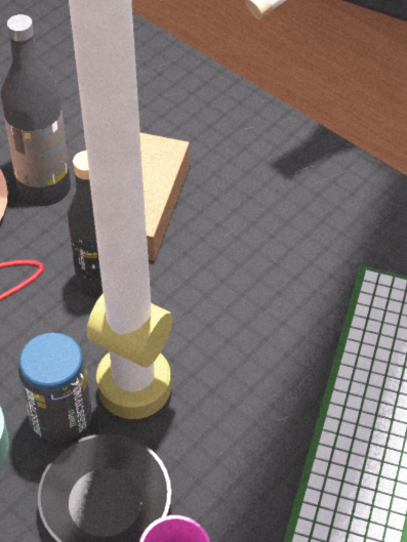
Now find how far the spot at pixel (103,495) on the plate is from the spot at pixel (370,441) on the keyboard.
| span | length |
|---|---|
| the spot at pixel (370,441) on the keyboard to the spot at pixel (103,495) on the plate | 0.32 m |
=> 0.32 m.
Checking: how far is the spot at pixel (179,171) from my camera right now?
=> 1.6 m.
